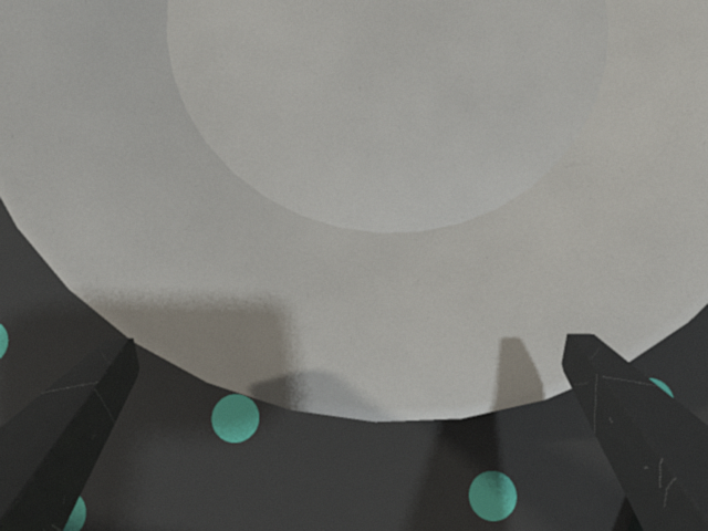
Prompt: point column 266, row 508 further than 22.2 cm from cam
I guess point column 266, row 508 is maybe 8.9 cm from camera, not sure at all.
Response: No.

